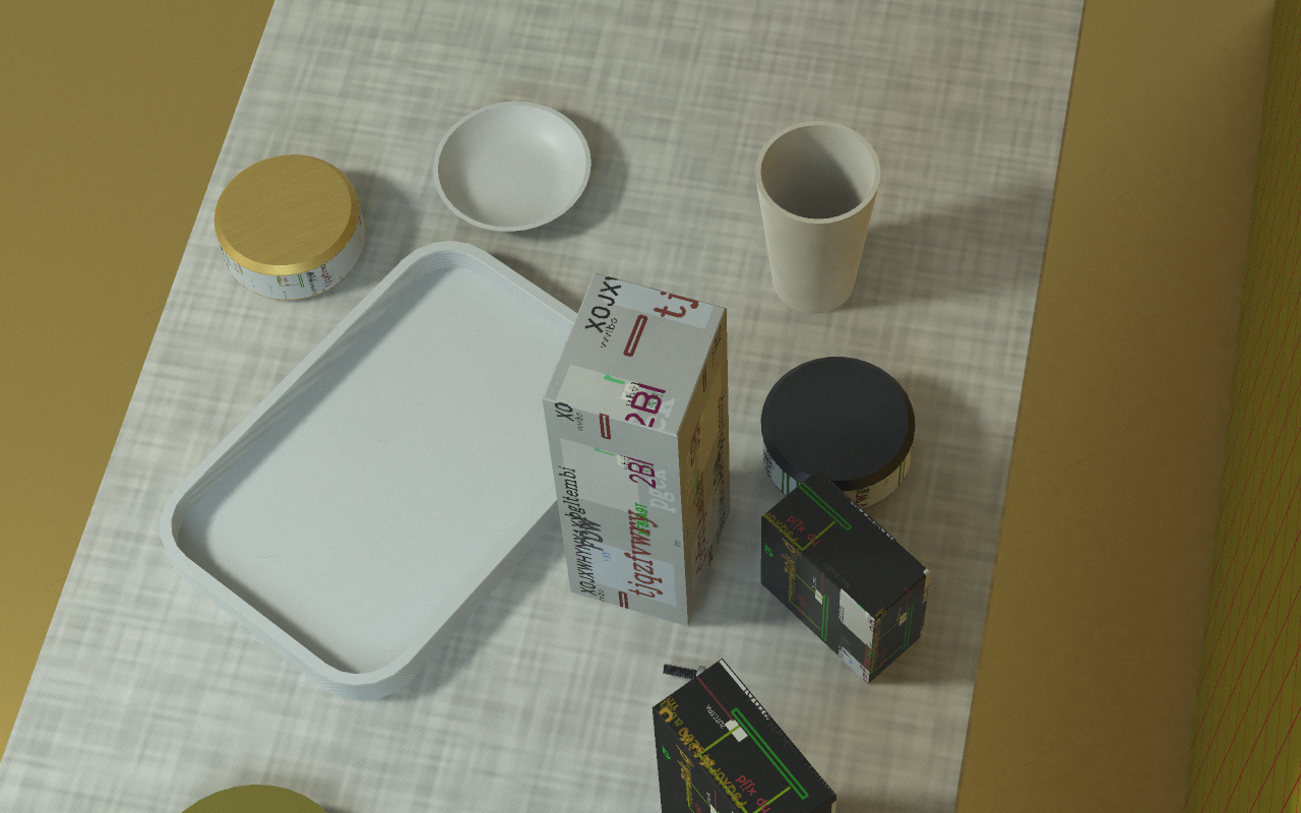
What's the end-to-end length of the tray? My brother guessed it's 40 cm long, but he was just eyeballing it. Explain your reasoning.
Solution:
Depth ~ 138.6 cm
Endpoints: (251, 631), (553, 297)
Apparent span = sqrt((553 - 251)**2 + (631 - 297)**2) = 450 px
Focal length ~ 2500 px
True span = depth * apparent span / focal length = 138.6 * 450 / 2500 = 24.9 cm
